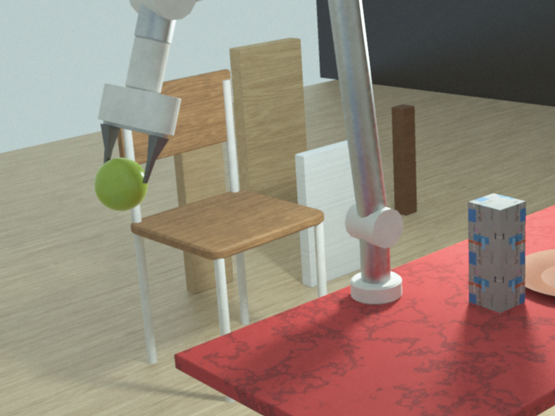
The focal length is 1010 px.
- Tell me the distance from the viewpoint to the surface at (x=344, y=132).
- 5.92 metres.
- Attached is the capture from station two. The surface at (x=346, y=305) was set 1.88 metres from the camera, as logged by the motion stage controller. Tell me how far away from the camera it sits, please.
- 1.88 metres.
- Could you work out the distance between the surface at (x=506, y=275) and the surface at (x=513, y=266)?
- 0.02 metres.
